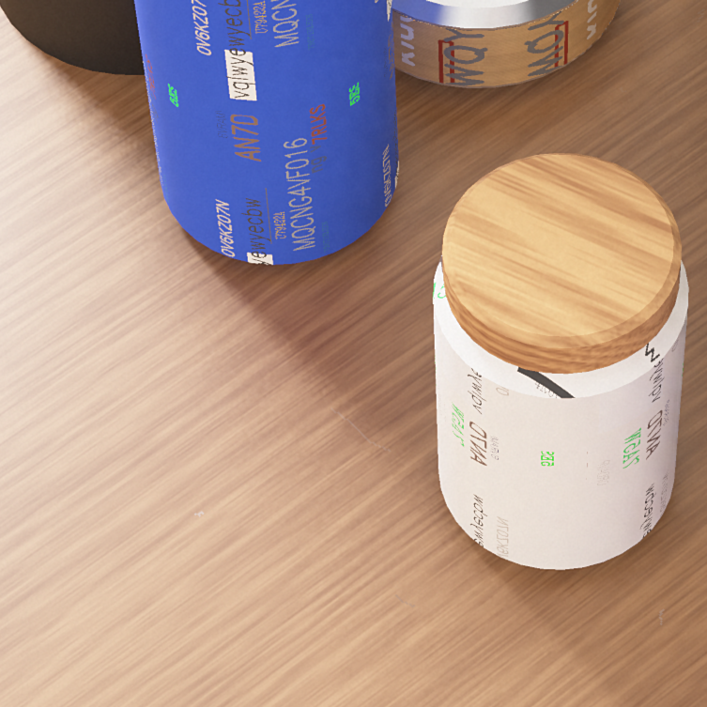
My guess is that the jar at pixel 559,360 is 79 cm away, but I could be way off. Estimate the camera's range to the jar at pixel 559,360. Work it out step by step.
Actual span ≈ 6.1 cm
Endpoints: (436, 361), (683, 361)
Span in pixels = 683 - 436 = 247 px
Focal length ≈ 3430 px
Distance = focal length × actual span / span in pixels = 3430 × 6.1 / 247 = 84.7 cm
